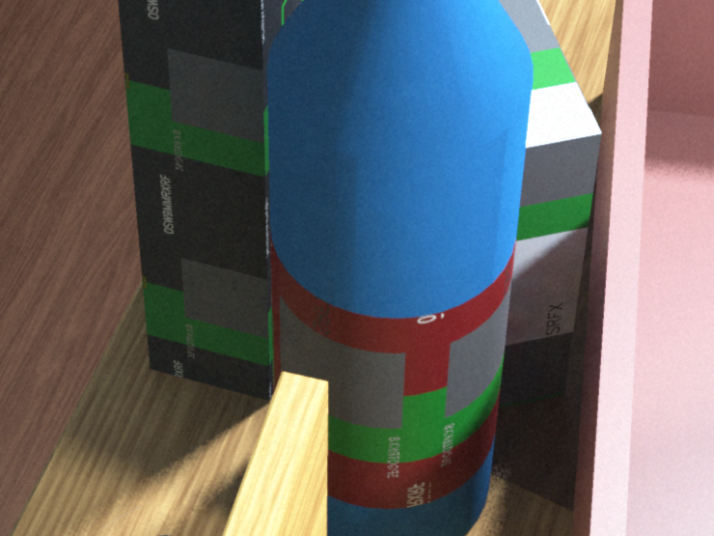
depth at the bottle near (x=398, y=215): 71.9 centimetres
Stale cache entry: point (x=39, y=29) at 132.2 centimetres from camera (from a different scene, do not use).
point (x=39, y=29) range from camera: 212.9 centimetres
